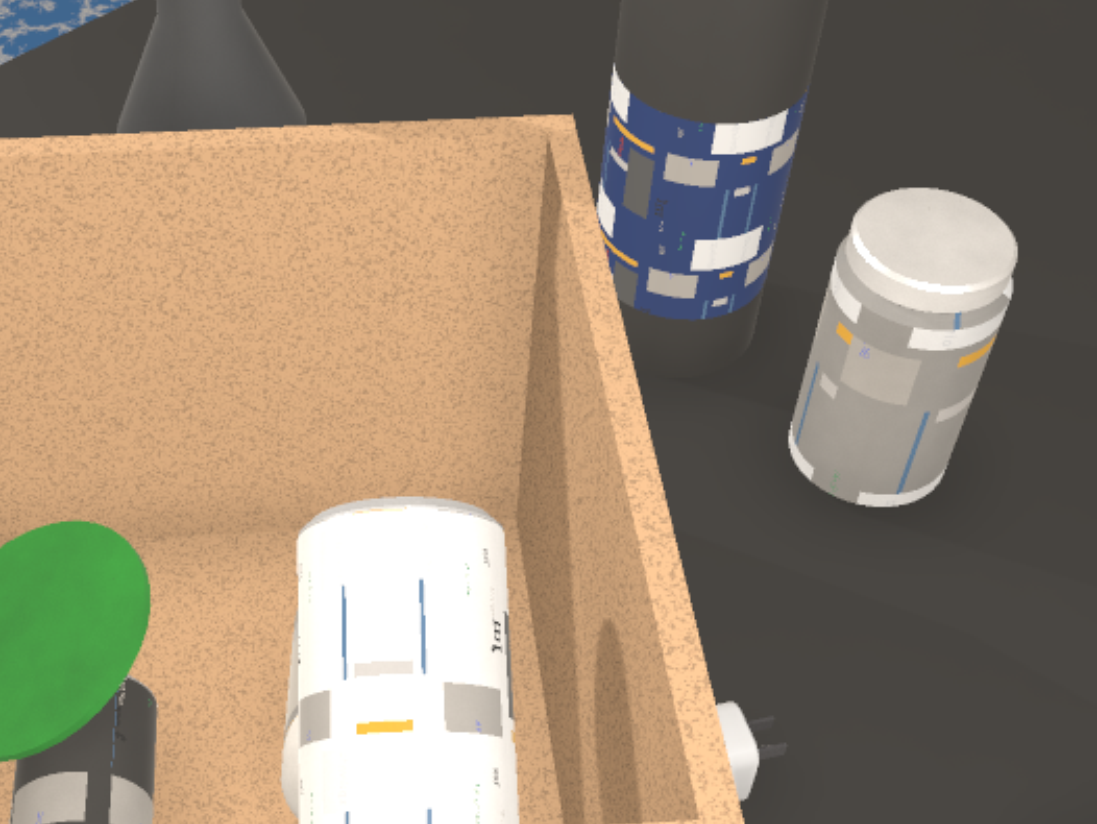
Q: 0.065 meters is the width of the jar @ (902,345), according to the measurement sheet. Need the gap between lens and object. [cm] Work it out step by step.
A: Physical size = 6.5 cm (given)
Edge pixels: (817, 324), (982, 368)
Size in the image = sqrt((982 - 817)^2 + (368 - 324)^2) = 171 px
Focal length: about 1560 px
Depth = focal length * physical size / size in the image = 1560 * 6.5 / 171 = 59.3 cm
